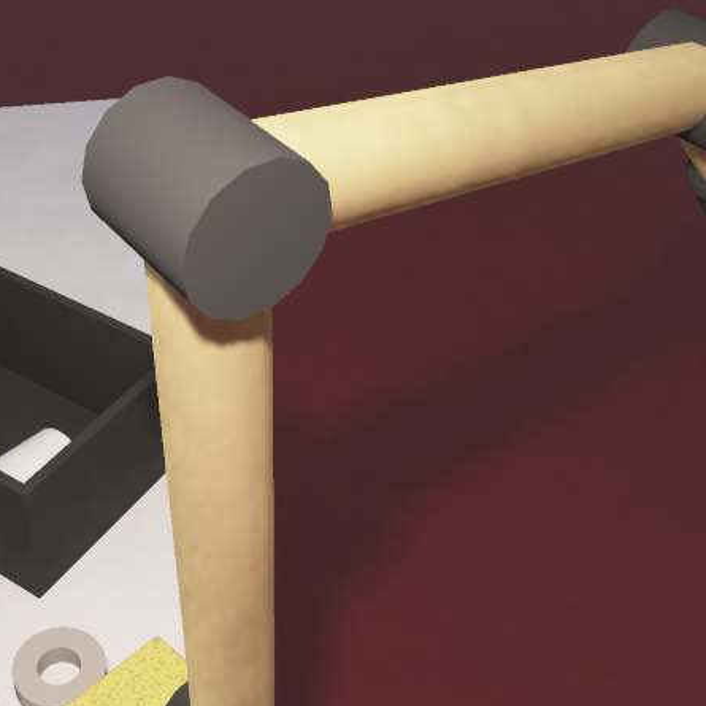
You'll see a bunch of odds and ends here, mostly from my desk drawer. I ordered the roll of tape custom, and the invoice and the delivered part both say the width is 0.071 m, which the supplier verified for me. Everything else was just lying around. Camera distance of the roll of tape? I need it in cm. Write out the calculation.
Real size ≈ 7.1 cm (given)
Opposite edges: (16, 696), (93, 637)
Apparent size = √((93 - 16)² + (696 - 637)²) = 97 px
Focal length ≈ 1120 px
Depth = focal length × real size / apparent size = 1120 × 7.1 / 97 = 82.0 cm
